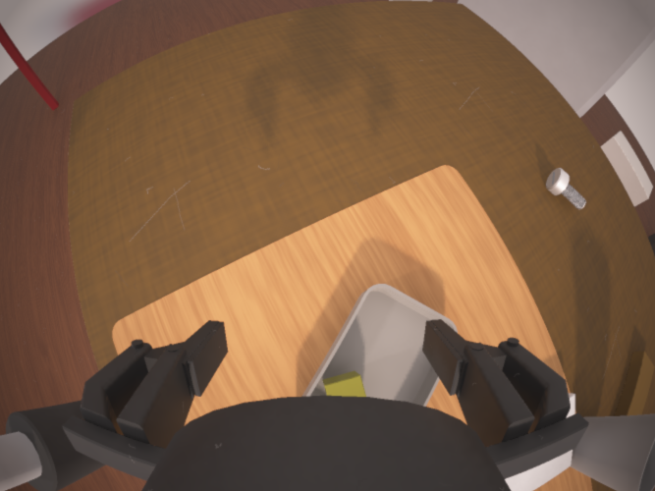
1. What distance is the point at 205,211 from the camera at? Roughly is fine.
approx. 9 inches
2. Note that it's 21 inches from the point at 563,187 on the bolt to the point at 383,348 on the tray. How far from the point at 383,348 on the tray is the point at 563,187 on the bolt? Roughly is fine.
21 inches
